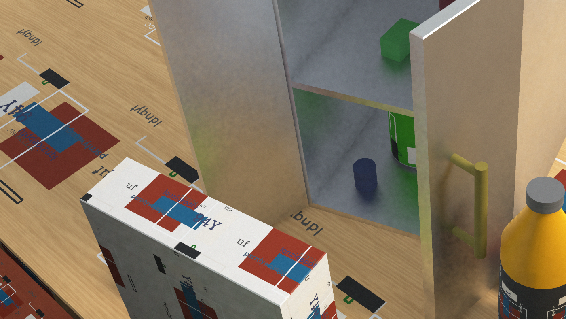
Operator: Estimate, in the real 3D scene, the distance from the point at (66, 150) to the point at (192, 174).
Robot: 18.5 cm
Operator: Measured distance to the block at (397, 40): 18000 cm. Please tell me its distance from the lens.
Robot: I think there's been a mix-up: it looks like 91 cm, not 18000 cm.
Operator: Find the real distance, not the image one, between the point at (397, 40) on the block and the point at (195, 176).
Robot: 33.6 cm
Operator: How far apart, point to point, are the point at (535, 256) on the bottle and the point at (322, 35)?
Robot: 33.8 cm
